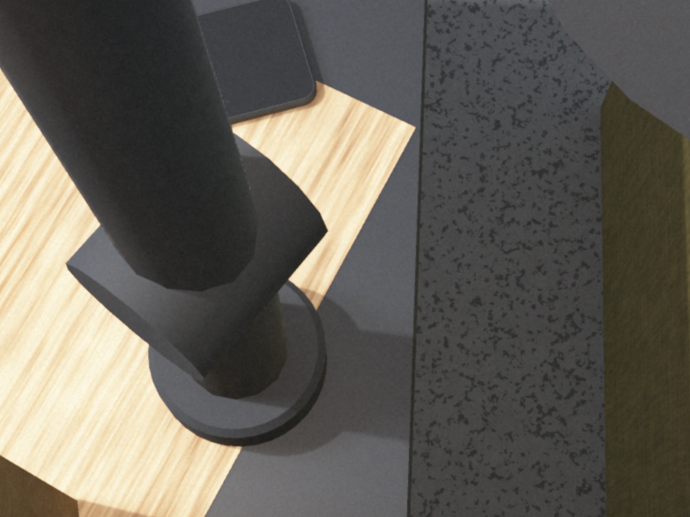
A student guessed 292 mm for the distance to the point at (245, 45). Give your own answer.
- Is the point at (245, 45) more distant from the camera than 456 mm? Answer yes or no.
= Yes
